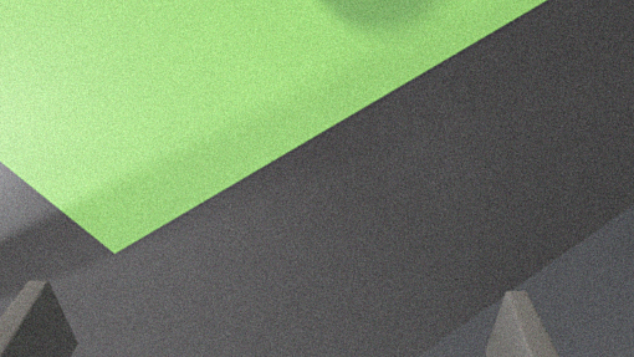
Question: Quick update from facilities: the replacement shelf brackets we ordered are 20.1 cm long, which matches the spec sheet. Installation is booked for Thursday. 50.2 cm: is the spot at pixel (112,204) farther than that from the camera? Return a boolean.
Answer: false

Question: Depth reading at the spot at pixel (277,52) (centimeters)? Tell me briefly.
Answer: The range from the camera to the spot at pixel (277,52) is 26.8 cm.

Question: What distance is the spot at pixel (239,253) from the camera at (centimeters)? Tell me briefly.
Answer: The range from the camera to the spot at pixel (239,253) is 35.8 cm.

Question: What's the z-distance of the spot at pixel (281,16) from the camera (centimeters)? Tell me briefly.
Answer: Seen from the camera, the spot at pixel (281,16) lies at a depth of 25.6 cm.

